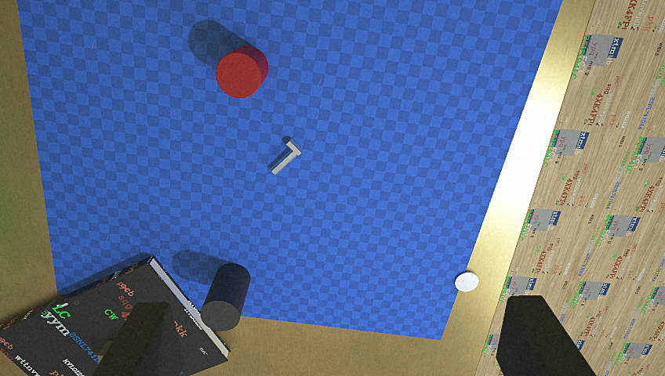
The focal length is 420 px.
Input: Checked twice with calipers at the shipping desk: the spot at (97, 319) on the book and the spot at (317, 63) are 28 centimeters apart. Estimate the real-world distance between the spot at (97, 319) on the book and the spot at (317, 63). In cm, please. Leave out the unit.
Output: 28
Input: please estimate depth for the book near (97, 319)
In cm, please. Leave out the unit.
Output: 35.4
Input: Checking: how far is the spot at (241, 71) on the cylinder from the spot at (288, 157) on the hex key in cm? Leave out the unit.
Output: 7.4
